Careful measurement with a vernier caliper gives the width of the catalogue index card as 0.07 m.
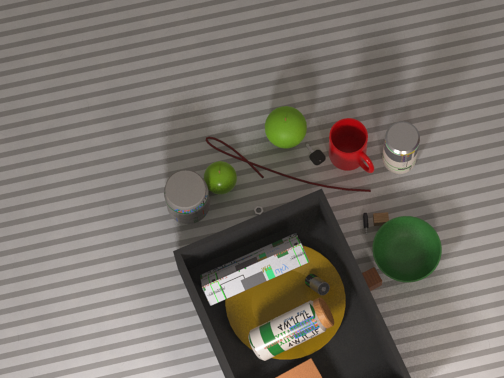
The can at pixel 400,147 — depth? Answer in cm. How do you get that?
Physical span ≈ 6.4 cm
Opposite edges: (384, 144), (417, 150)
Apparent span = √((417 − 384)² + (150 − 144)²) = 34 px
Focal length ≈ 1610 px
Distance = focal length × physical span ÷ apparent span = 1610 × 6.4 ÷ 34 = 303.1 cm
